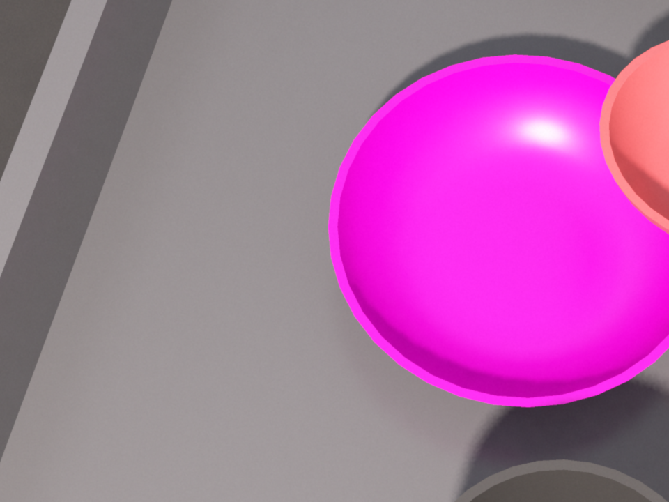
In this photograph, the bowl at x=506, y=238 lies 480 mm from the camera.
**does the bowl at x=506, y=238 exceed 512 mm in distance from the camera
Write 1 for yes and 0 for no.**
0

